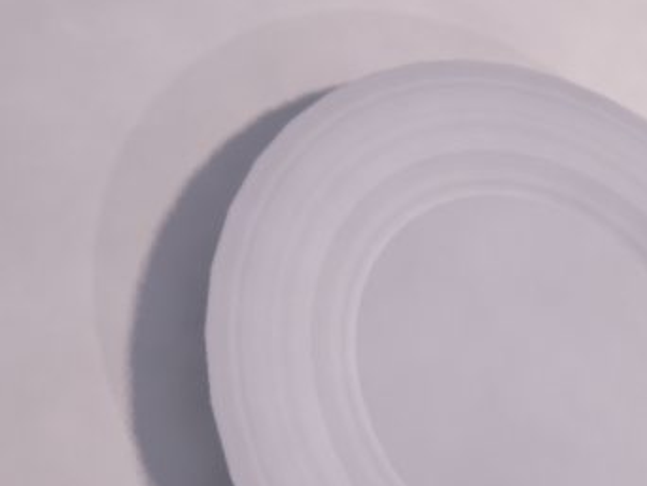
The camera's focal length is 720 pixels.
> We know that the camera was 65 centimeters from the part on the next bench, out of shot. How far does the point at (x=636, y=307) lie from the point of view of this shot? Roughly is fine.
about 30 centimeters
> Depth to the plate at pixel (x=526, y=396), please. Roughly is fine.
about 26 centimeters
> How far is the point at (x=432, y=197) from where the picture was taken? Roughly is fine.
about 29 centimeters
